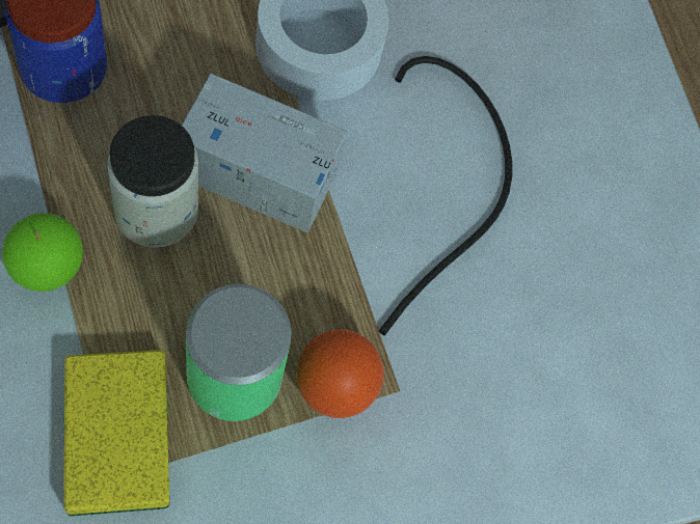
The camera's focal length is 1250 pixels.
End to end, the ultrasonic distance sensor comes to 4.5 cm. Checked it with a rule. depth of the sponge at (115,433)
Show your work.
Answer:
True size ≈ 11.6 cm
Endpoints: (112, 353), (117, 512)
Apparent size = √((117 - 112)² + (512 - 353)²) = 159 px
Depth = focal length · true size / apparent size = 1250 · 11.6 / 159 = 91.2 cm
